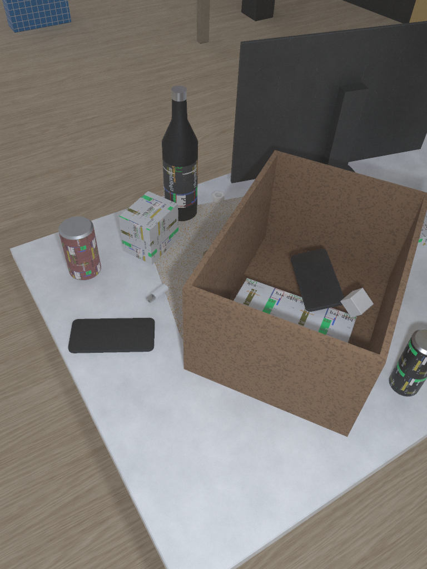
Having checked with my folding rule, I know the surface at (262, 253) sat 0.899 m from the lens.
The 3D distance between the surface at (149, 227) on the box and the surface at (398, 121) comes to 0.515 m.
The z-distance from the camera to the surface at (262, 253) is 0.899 m.
